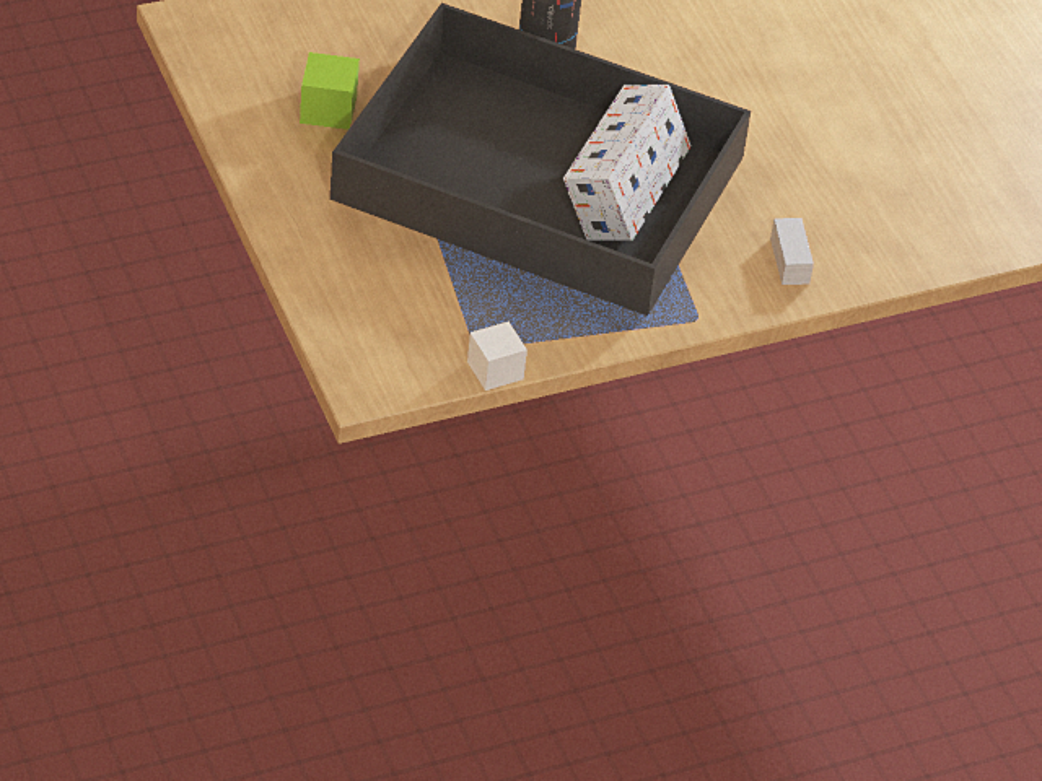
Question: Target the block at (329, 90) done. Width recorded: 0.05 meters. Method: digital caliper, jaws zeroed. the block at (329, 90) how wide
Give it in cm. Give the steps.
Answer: True span: about 5.0 cm (from the question)
There's nothing to calculate: the width is 5.0 cm.
